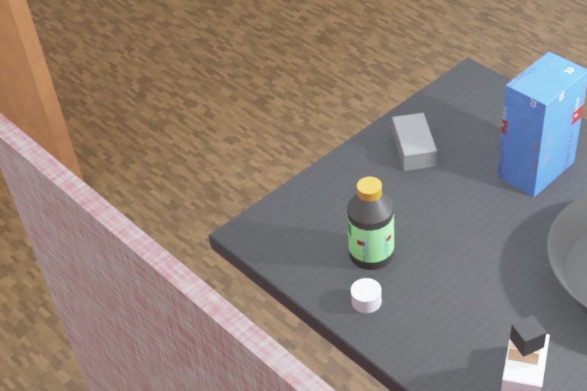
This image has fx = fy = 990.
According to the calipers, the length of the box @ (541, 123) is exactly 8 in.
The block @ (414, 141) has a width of 2 in.
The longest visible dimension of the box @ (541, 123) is 8 in.
